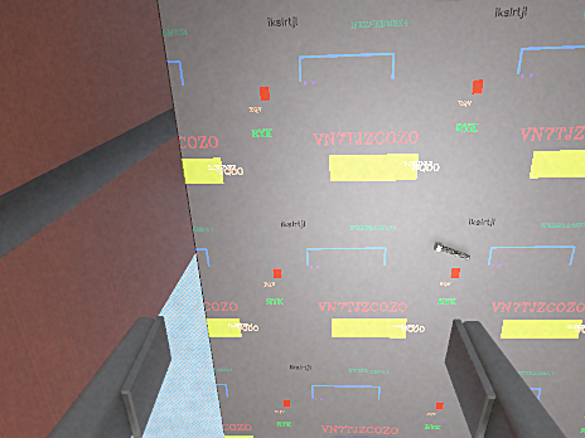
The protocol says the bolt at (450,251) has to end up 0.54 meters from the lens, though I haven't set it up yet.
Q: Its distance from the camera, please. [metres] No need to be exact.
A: around 0.46 meters
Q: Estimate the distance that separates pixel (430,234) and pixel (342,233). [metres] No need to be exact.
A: around 0.09 meters
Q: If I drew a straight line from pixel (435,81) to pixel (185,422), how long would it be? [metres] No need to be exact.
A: around 1.8 meters
